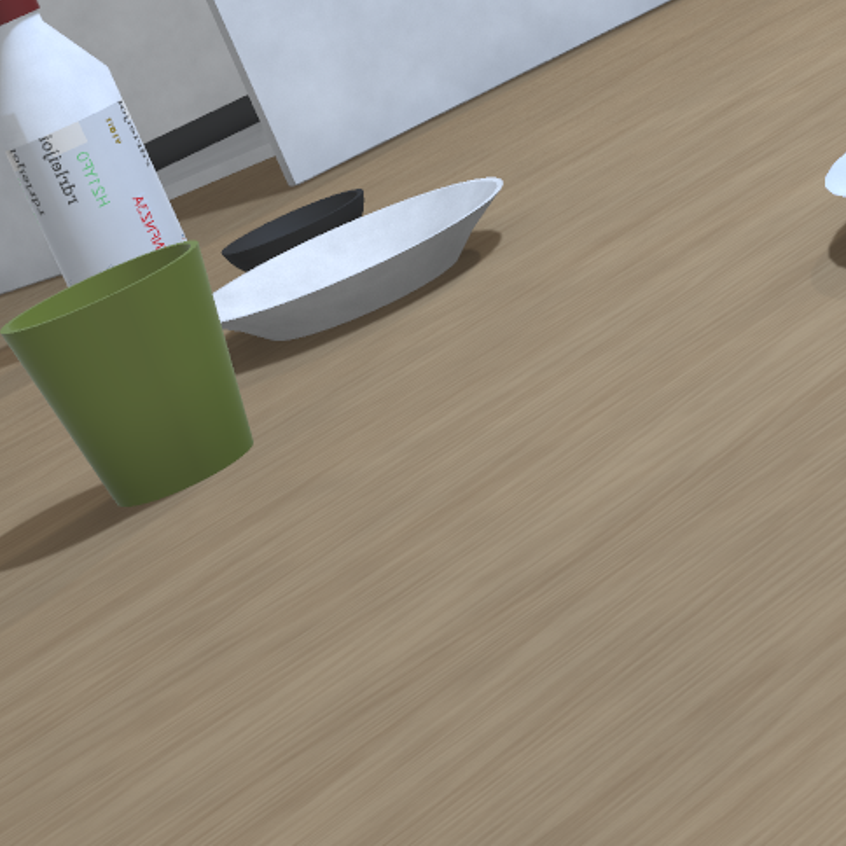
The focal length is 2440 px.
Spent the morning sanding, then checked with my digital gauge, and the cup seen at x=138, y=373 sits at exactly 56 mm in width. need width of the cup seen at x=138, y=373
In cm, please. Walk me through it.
Physical size = 5.6 cm (your figure)
There's nothing to calculate: the width is 5.6 cm.
